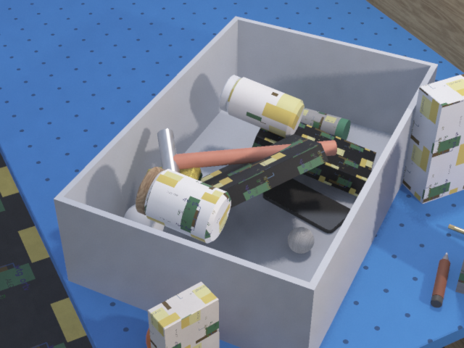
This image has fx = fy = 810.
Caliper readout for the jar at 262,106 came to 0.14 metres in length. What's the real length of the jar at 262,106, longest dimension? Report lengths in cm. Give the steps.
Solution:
Physical size ≈ 14.0 cm (your figure)
So the length is 14.0 cm.
